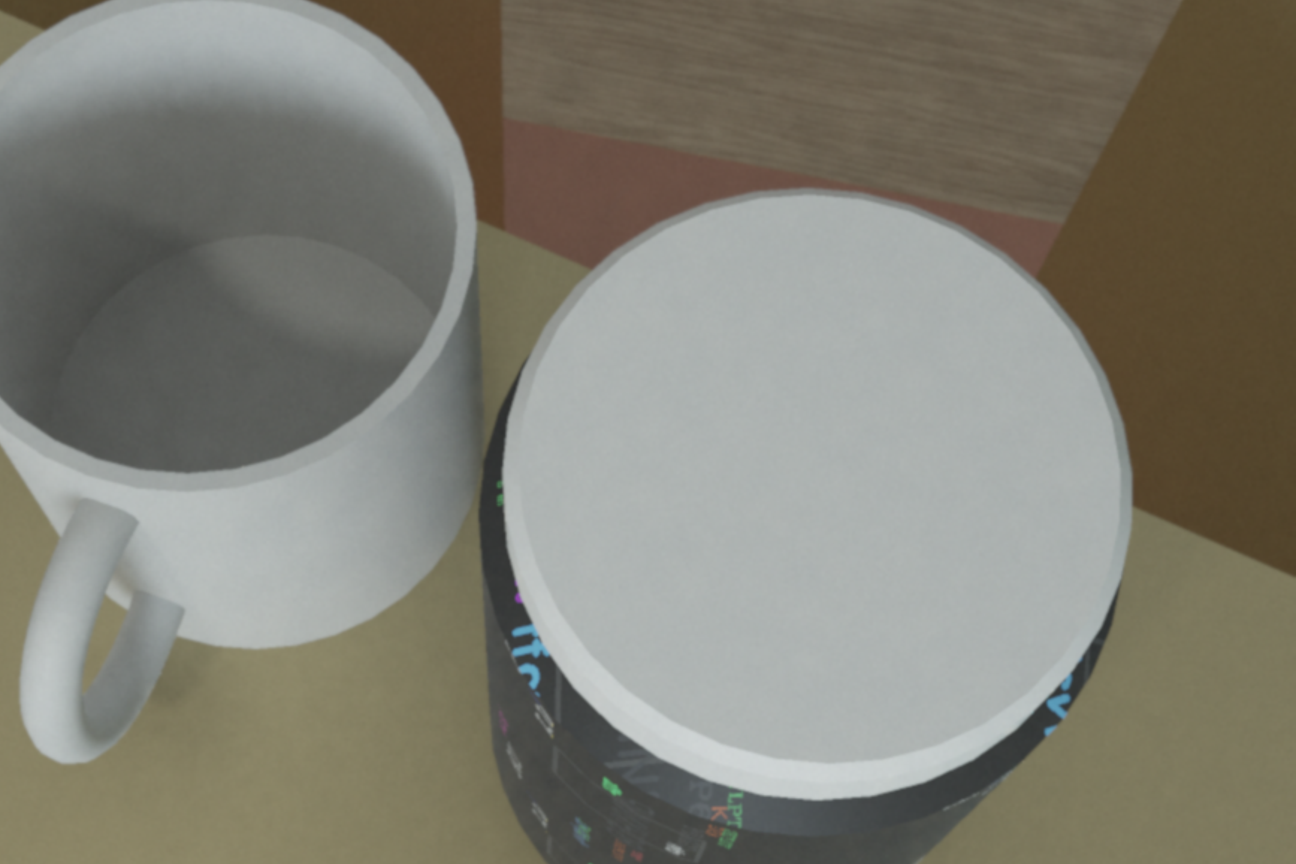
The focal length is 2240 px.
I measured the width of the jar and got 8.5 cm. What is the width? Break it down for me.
Physical size ≈ 8.5 cm (as stated)
Answer: 8.5 cm
